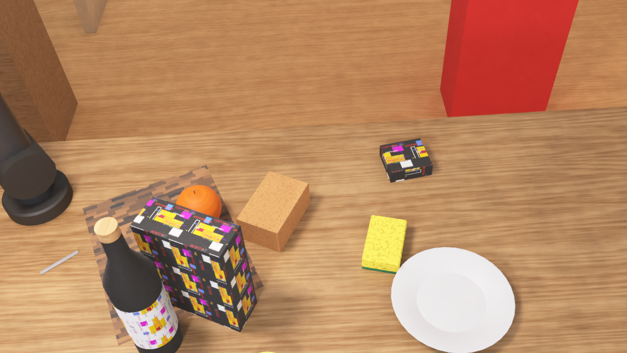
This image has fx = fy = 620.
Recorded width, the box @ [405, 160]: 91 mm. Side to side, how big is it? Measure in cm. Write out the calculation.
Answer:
Real span = 9.1 cm, as given
No estimate is needed, so the answer is 9.1 cm.
